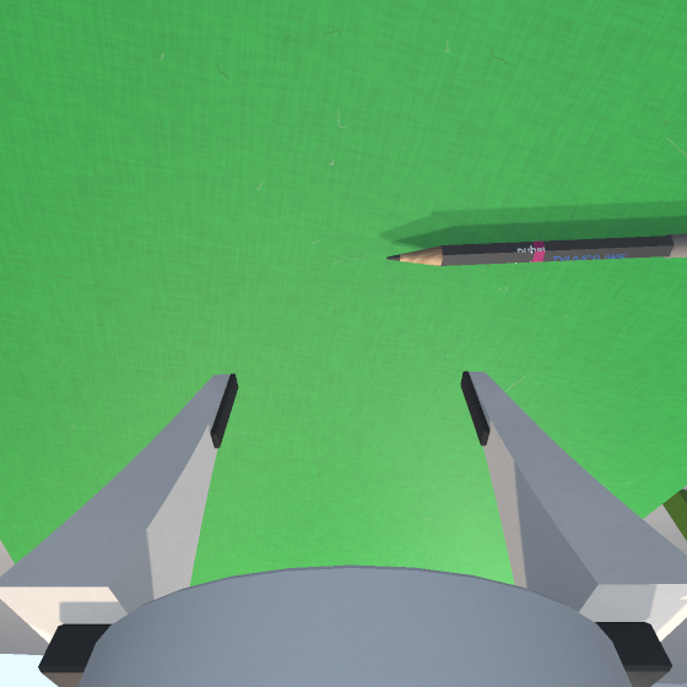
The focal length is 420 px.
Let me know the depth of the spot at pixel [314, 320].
22.7 centimeters
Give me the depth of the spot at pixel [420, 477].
32.1 centimeters
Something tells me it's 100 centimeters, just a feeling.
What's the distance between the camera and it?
32.1 centimeters
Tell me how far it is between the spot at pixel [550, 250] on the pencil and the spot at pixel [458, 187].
5.2 centimeters
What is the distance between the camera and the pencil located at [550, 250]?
19.2 centimeters
